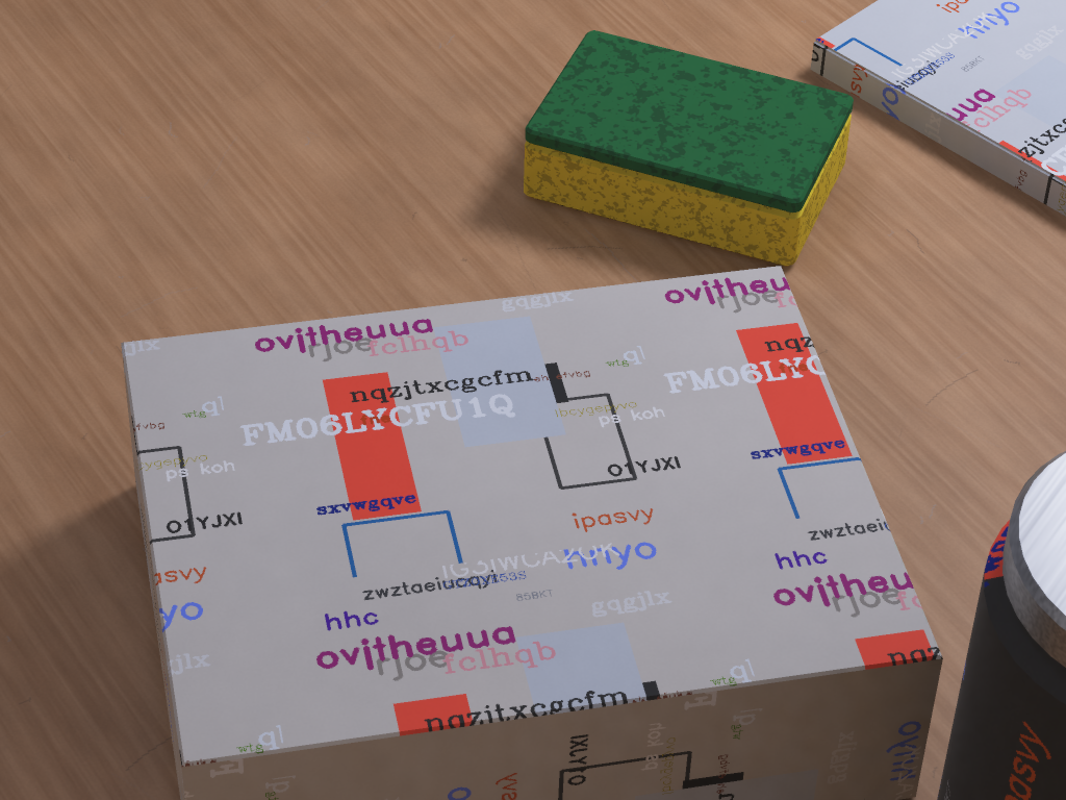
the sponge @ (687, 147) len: 11cm
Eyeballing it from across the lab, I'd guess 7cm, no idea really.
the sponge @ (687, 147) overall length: 11cm
